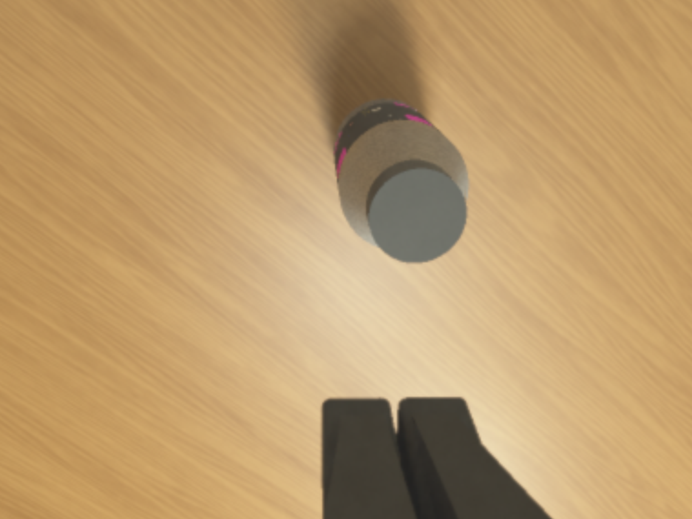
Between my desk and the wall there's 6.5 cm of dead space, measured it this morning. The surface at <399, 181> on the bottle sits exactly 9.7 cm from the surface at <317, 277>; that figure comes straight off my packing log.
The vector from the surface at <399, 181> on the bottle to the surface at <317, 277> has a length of 9.7 cm.
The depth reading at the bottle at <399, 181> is 13.8 cm.
